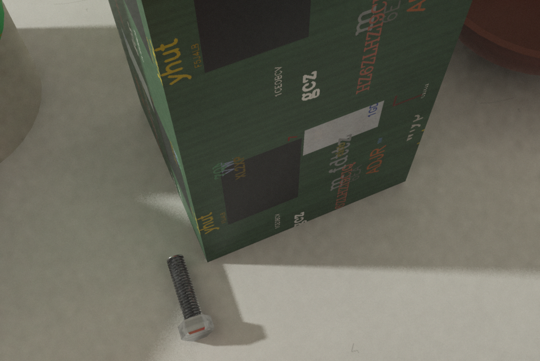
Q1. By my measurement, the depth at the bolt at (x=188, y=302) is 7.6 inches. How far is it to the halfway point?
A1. 3.8 inches.

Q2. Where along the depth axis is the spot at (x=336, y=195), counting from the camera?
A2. 8.1 inches.

